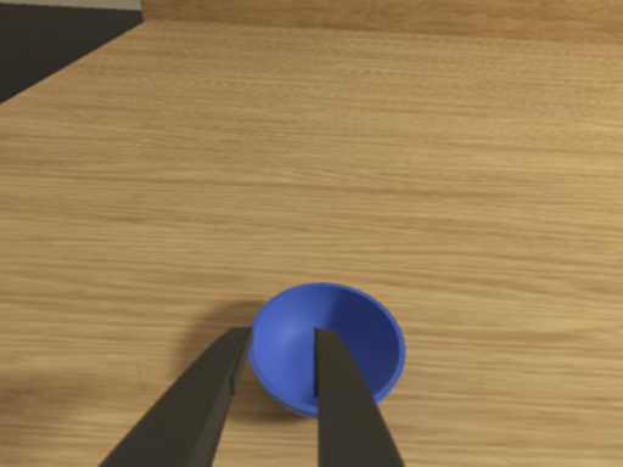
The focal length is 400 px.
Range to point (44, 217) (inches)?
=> 12.7 inches
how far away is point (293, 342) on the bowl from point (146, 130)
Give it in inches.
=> 13.4 inches
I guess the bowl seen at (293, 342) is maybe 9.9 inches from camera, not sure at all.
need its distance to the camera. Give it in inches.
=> 9.2 inches
